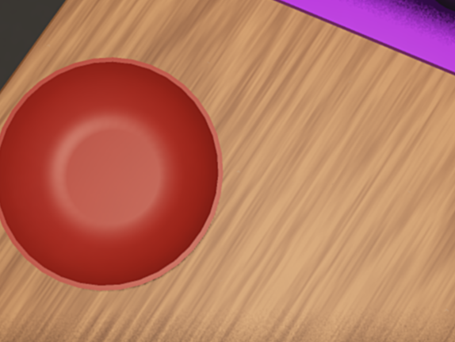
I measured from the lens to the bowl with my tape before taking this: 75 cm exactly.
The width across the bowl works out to 17.4 cm.
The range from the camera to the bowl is 75 cm.
